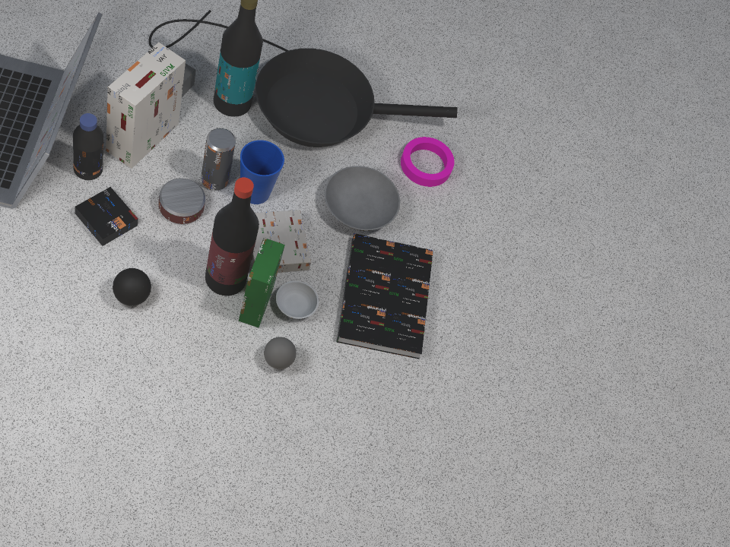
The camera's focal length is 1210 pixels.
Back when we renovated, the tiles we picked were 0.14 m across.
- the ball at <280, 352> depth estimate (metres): 2.1
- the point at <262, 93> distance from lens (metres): 2.42
